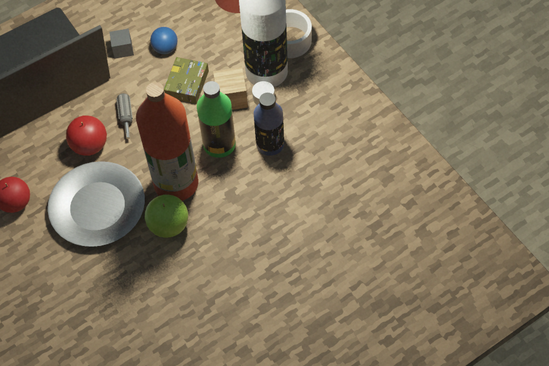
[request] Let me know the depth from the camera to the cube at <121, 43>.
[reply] 2.08 meters
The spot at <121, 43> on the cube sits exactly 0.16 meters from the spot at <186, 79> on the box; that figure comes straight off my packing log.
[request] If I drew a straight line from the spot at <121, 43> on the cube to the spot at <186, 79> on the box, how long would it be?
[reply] 0.16 meters
